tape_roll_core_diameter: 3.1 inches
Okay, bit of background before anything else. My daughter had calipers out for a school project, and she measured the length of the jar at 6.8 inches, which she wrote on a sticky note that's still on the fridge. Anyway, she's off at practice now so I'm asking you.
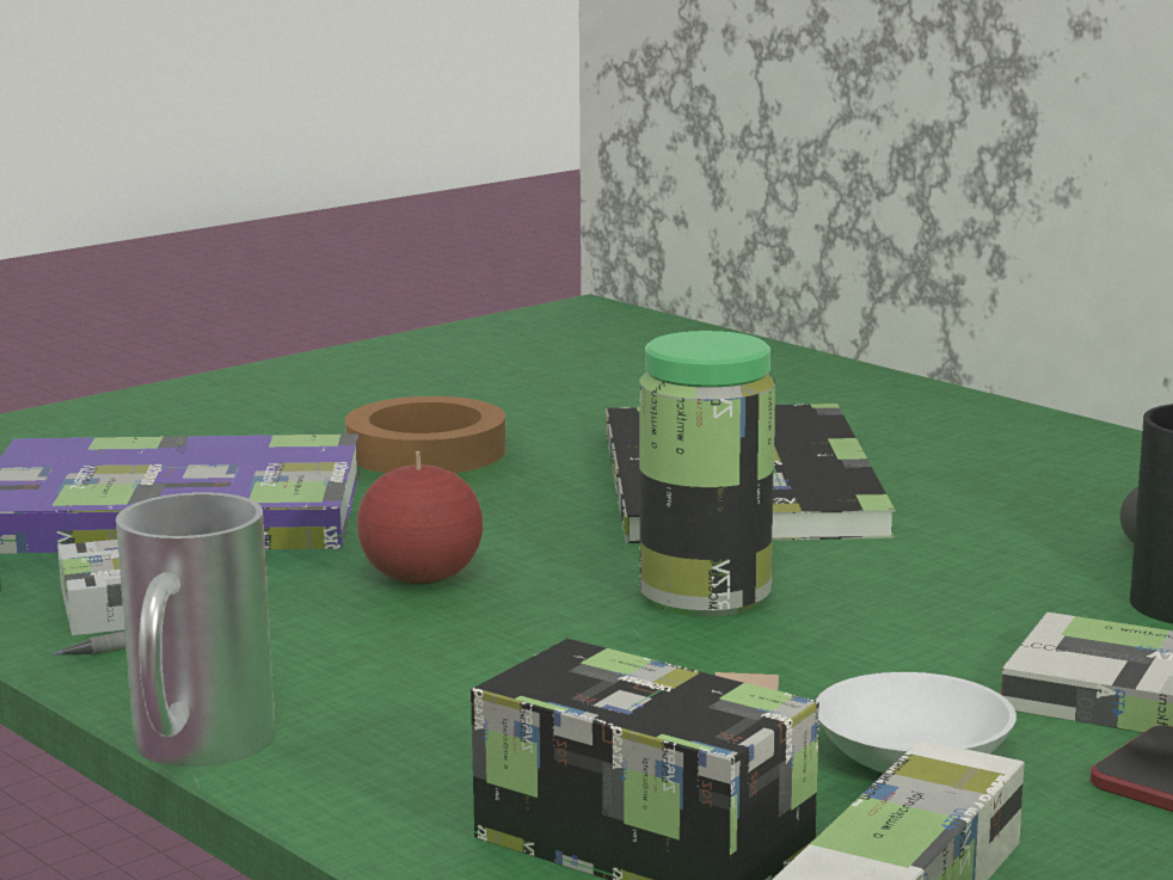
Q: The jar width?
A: The span of the jar from edge to edge is 3.2 inches.
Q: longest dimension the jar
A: Along its longest axis, the jar measures 6.8 inches.
